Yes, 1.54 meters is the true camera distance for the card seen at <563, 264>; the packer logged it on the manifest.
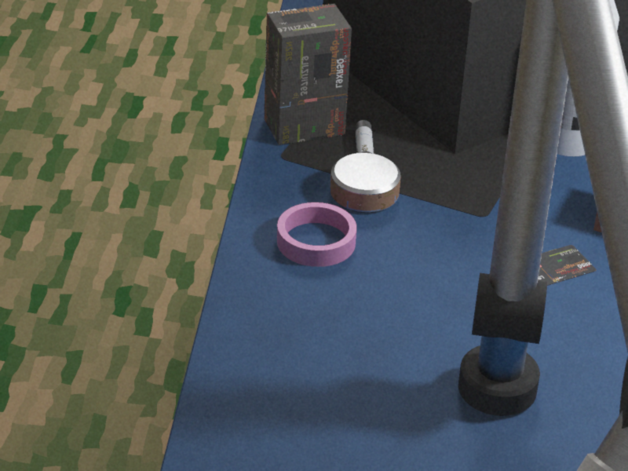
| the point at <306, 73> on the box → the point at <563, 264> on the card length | 0.32 meters |
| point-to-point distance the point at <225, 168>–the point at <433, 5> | 0.96 meters |
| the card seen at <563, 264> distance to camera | 1.54 meters |
